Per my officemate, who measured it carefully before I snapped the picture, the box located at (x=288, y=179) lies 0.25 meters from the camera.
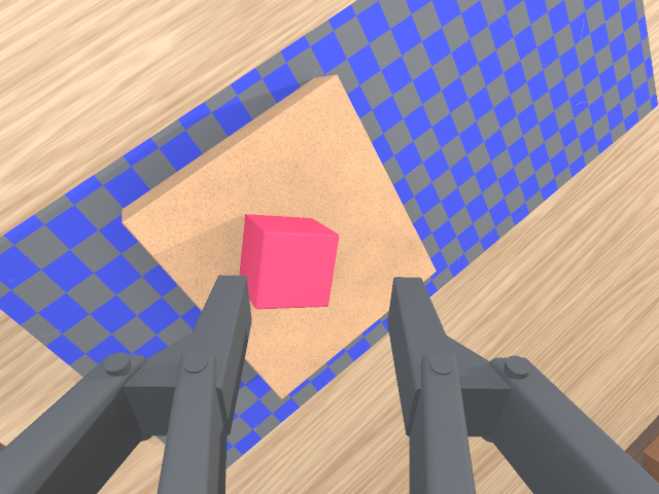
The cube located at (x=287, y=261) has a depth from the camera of 0.22 meters.
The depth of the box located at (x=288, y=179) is 0.25 meters.
